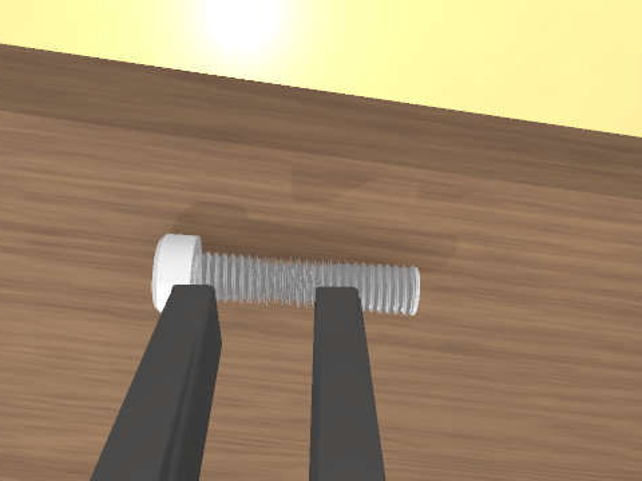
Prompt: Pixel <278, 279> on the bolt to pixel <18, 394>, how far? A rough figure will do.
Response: 8 cm

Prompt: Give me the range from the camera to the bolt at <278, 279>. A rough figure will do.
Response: 13 cm

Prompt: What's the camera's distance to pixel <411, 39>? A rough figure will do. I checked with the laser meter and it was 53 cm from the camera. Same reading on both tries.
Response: 53 cm

